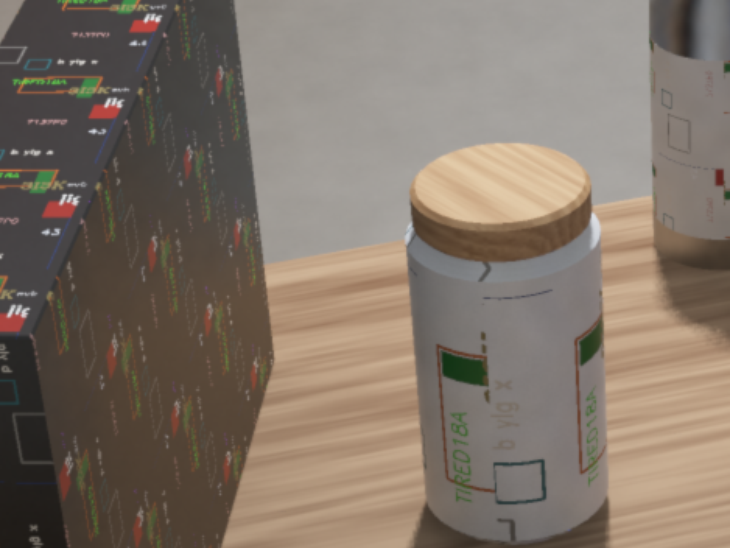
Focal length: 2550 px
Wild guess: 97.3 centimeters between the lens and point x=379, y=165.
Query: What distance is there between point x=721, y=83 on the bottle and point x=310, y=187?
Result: They're about 203.4 centimeters apart.
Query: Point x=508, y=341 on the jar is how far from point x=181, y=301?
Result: Close to 11.1 centimeters.
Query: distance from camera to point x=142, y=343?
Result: Its depth is about 80.8 centimeters.
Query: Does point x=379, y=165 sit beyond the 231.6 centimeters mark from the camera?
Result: Yes
